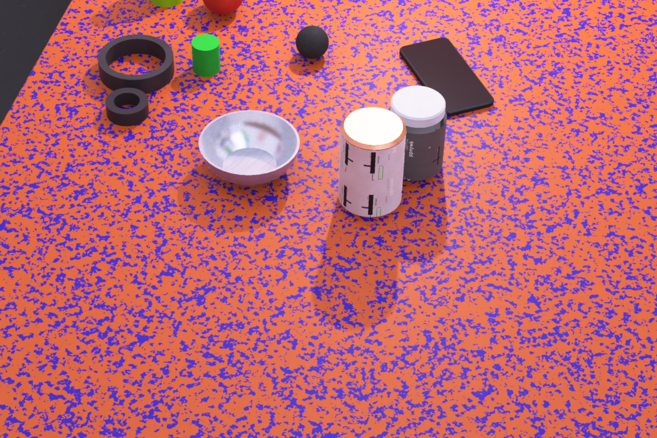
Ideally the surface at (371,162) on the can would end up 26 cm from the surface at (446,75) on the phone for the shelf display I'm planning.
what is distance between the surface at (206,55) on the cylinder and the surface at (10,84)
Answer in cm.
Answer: 157 cm.
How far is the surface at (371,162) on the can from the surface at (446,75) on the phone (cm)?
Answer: 29 cm.
